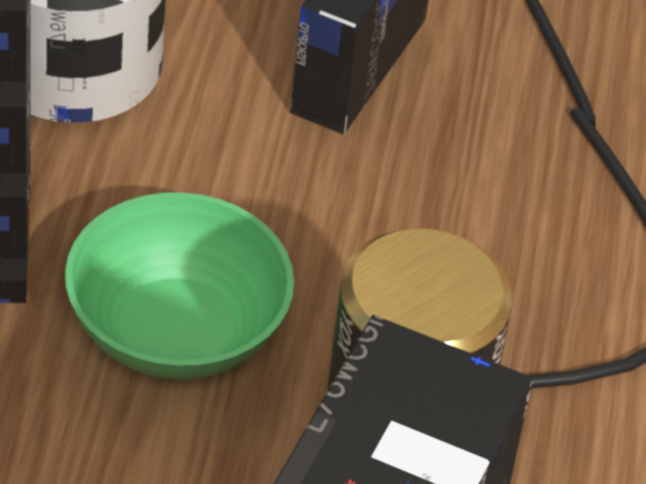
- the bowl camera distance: 1185 mm.
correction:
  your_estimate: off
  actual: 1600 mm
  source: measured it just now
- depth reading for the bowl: 1600 mm.
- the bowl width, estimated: 131 mm.
